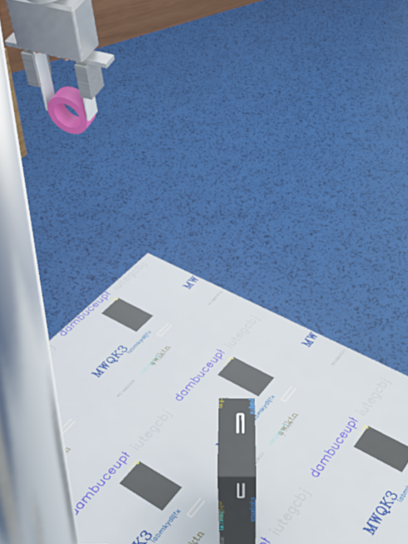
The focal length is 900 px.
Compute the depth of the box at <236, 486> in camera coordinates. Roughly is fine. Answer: ~86 cm
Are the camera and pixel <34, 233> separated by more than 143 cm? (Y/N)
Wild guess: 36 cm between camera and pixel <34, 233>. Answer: Y
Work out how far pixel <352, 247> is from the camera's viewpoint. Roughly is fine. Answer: ~262 cm
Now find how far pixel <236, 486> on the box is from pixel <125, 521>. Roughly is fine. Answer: ~22 cm
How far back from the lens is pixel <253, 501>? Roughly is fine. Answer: ~87 cm
